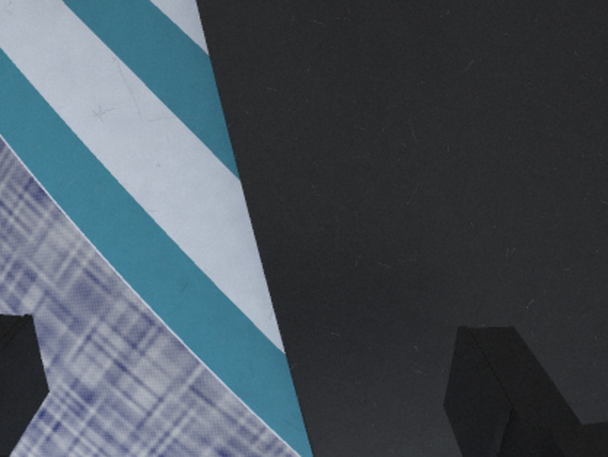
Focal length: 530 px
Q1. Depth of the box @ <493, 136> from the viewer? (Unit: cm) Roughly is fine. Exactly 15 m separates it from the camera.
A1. Roughly 15 cm. The 15 m figure must have the wrong number or unit.

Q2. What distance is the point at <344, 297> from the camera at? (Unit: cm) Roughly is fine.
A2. 16 cm

